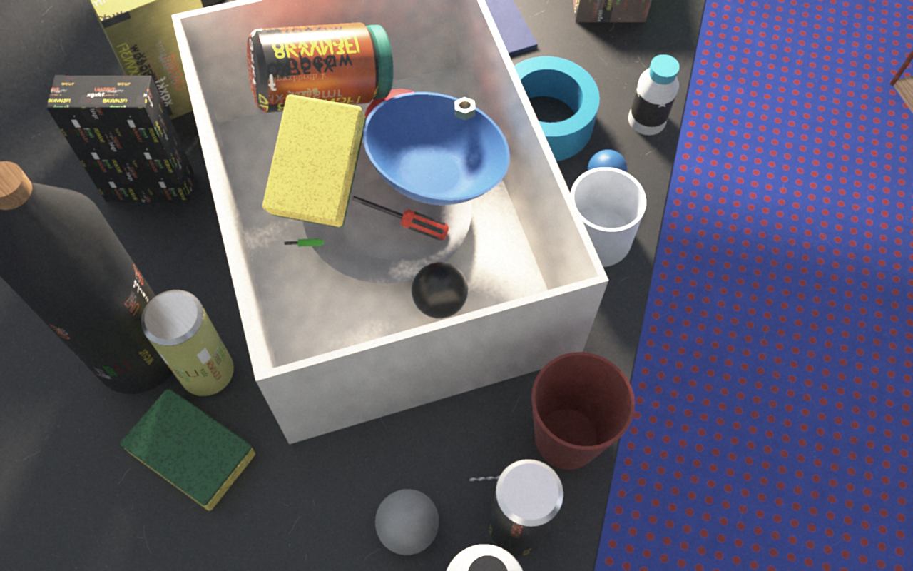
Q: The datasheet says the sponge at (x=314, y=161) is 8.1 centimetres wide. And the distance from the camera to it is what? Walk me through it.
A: Actual span ≈ 8.1 cm (from the question)
Opposite edges: (274, 152), (355, 169)
Span in pixels = √((355 − 274)² + (169 − 152)²) = 83 px
Focal length ≈ 890 px
Distance from the camera = focal length × actual span ÷ span in pixels = 890 × 8.1 ÷ 83 = 86.9 cm
